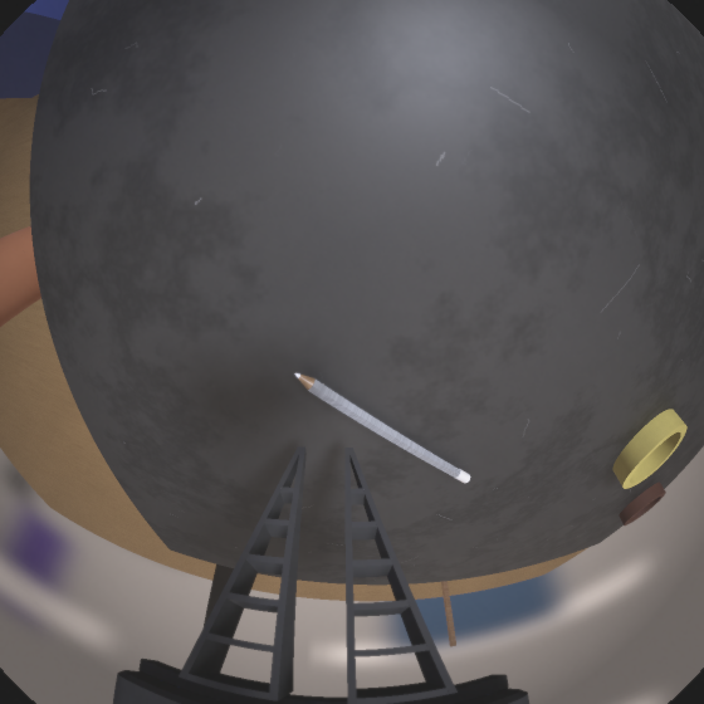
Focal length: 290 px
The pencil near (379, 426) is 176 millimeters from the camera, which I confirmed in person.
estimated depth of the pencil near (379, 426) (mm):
176
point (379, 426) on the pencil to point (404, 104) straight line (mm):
171
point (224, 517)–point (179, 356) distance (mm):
220
